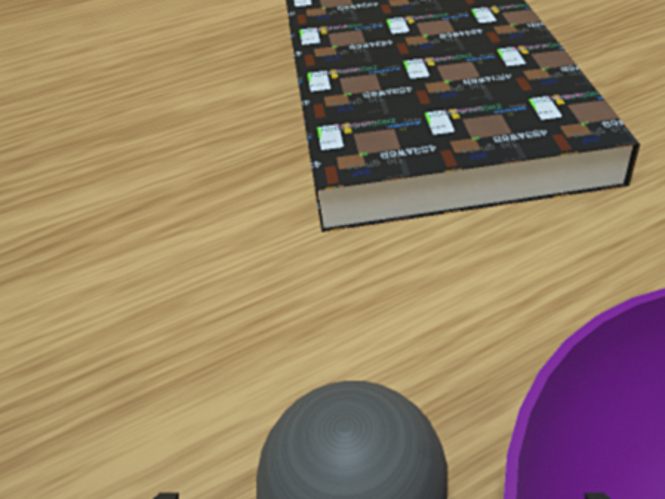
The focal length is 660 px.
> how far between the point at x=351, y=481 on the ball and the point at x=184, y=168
228 mm
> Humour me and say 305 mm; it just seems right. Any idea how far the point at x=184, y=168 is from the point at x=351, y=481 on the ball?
228 mm
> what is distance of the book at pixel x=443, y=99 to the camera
333 mm
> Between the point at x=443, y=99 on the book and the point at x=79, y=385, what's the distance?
211 mm
